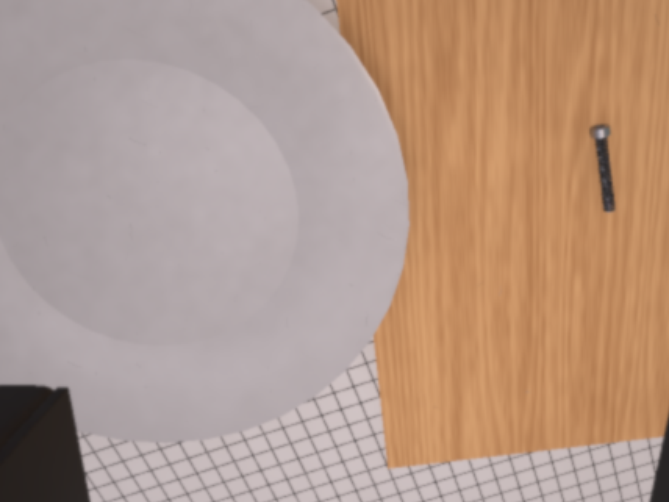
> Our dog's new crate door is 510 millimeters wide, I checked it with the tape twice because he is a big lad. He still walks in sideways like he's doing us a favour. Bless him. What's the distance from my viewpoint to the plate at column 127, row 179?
262 millimeters
